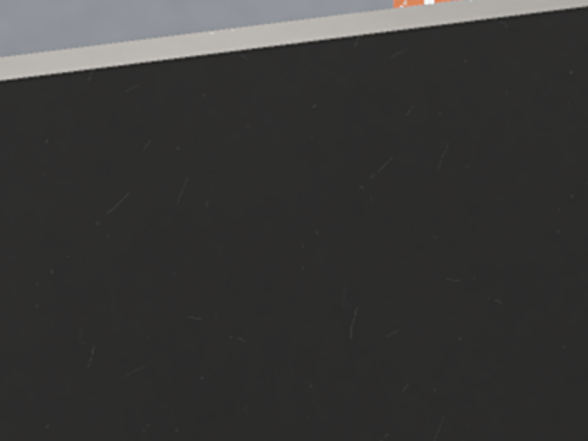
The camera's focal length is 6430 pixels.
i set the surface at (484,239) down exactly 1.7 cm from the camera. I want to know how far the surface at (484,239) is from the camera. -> It looks closer to 1.7 metres, so I'd double-check that 1.7 cm.
